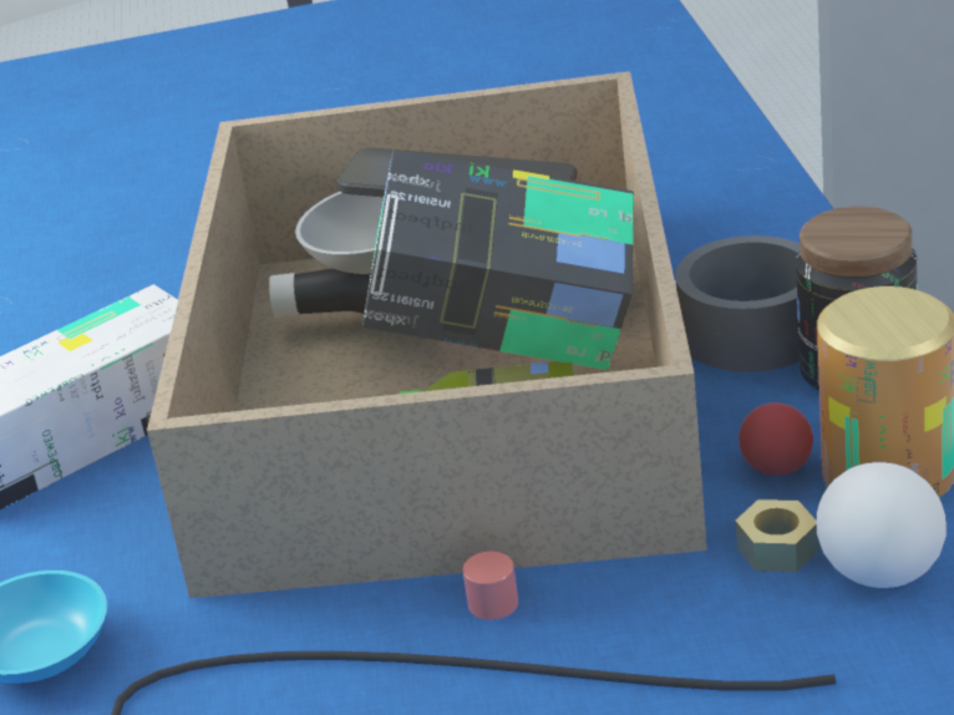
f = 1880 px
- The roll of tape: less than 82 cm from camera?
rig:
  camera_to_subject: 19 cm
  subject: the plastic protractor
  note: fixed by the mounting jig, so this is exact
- No.
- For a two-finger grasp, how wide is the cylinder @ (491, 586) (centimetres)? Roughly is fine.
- Approximately 3 cm.
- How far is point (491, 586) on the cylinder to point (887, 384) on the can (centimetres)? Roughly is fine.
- I'd say 24 cm.
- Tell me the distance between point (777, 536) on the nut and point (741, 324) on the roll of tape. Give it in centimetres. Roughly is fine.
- About 20 cm apart.
